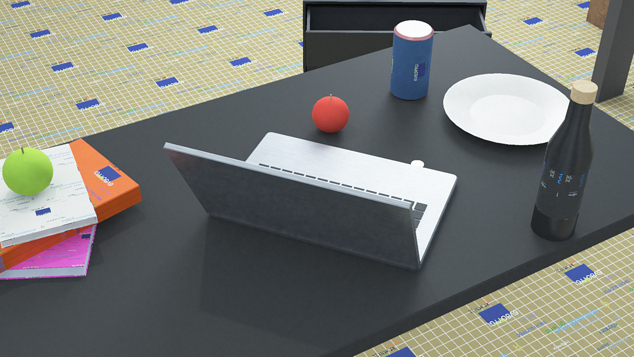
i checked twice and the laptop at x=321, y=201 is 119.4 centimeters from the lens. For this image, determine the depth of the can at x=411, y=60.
164.9 centimeters
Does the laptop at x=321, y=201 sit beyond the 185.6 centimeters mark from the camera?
No
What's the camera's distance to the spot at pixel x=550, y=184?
132.1 centimeters
